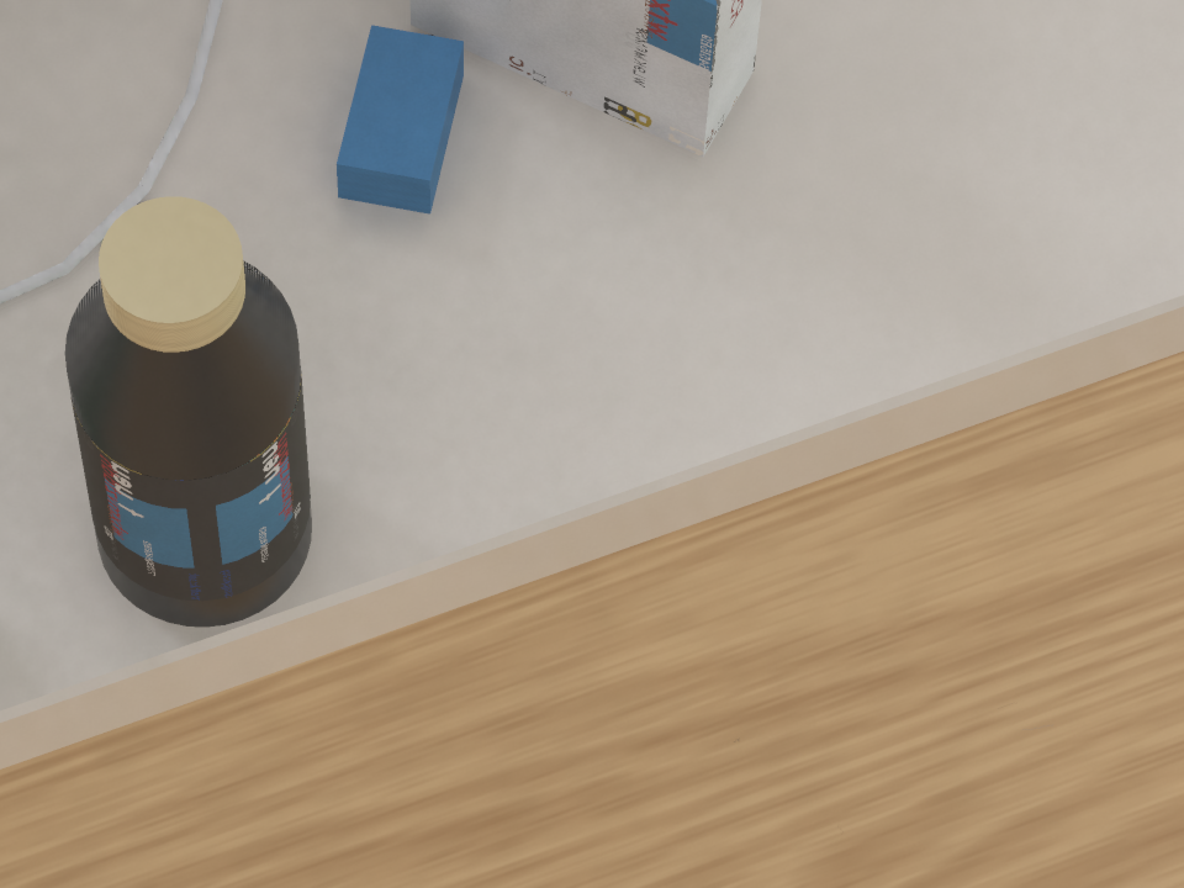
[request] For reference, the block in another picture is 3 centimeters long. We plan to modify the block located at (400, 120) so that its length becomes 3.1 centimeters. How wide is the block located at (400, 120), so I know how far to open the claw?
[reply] 2.5 centimeters
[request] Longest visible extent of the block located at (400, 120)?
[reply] 4.3 centimeters
